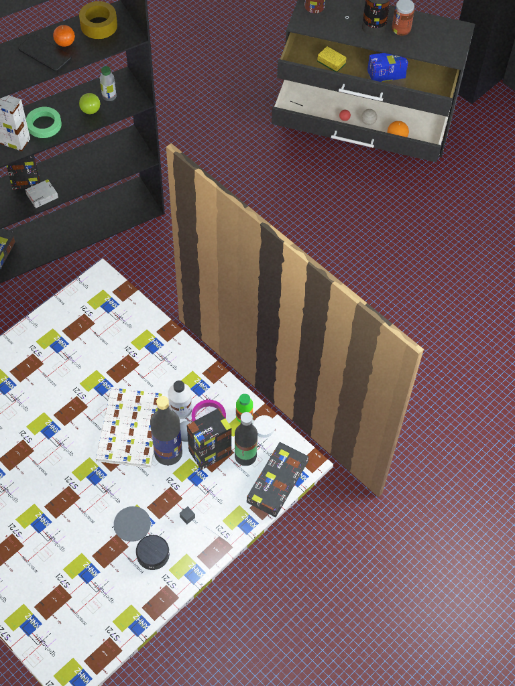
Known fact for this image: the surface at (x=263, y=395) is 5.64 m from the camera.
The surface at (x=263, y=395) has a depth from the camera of 5.64 m.
